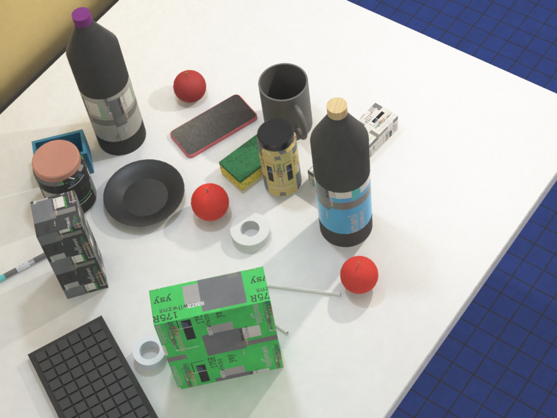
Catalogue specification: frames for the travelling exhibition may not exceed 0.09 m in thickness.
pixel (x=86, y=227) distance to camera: 1.73 m
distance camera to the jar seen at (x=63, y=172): 1.81 m
